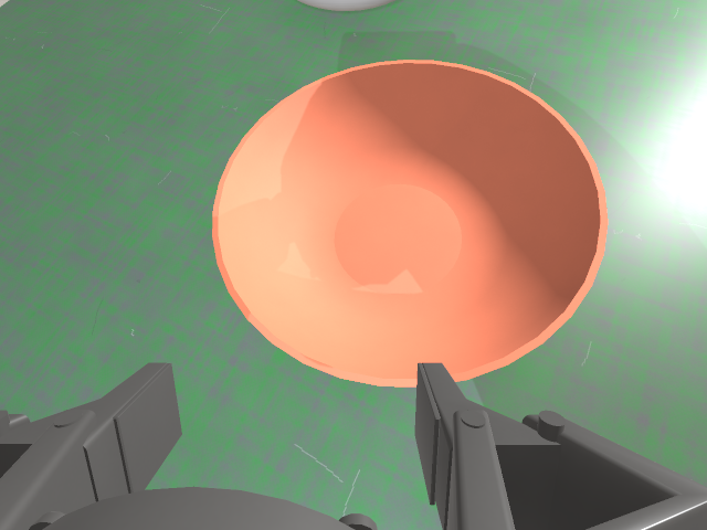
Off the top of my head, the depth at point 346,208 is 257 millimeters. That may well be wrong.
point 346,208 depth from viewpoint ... 230 millimeters.
